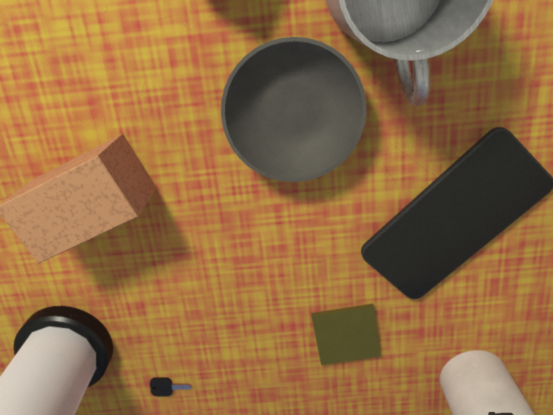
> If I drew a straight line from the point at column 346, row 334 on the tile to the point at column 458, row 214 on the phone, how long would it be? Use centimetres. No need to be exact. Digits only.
16
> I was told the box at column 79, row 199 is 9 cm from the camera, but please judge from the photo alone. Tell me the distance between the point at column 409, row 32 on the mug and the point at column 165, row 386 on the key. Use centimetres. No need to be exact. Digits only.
41
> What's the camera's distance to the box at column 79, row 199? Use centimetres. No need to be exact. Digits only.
36
